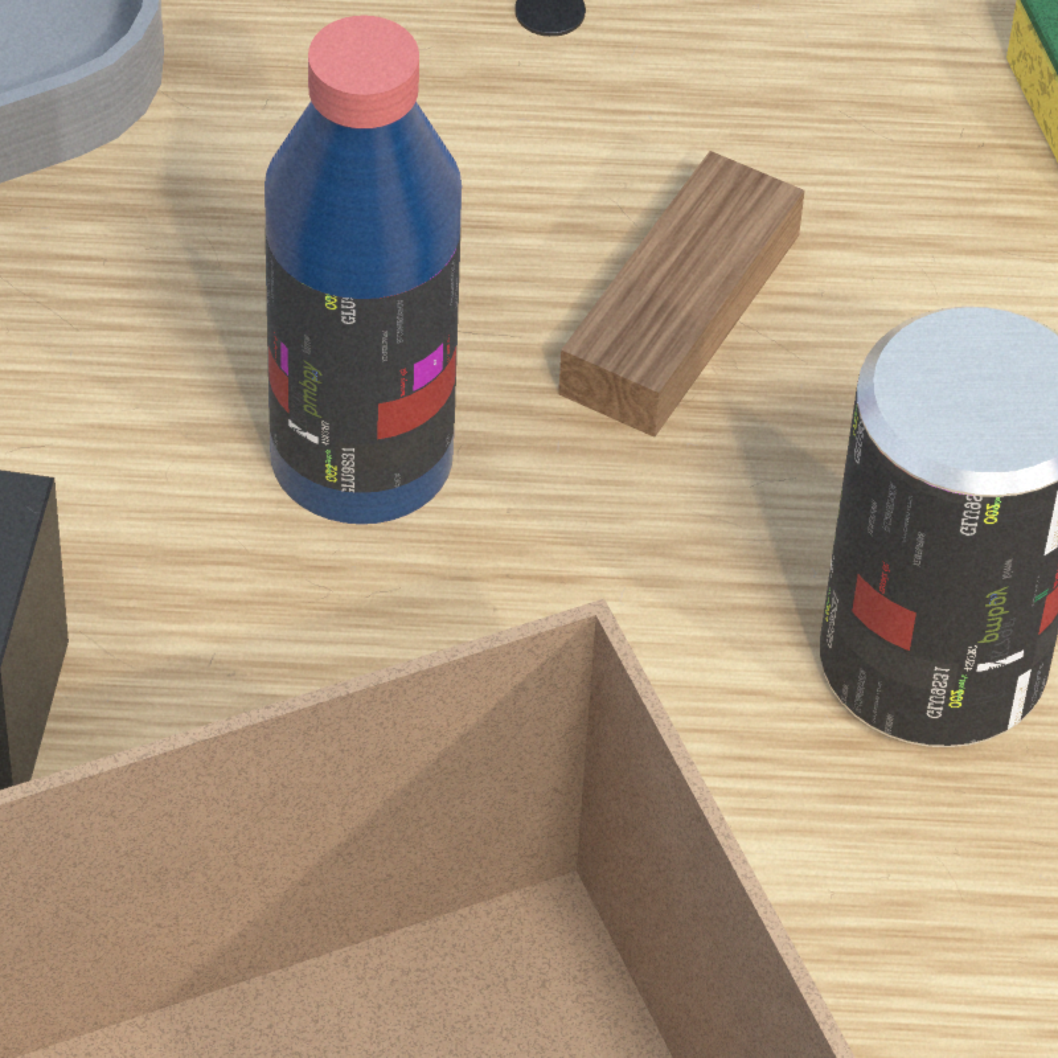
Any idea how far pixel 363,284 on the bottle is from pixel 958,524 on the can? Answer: 178 mm
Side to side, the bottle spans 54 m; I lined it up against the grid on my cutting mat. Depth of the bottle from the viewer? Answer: 1171 mm
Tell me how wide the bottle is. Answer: I think there's been a mix-up: it looks like 54 mm, not 54 m.
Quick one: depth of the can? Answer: 1120 mm
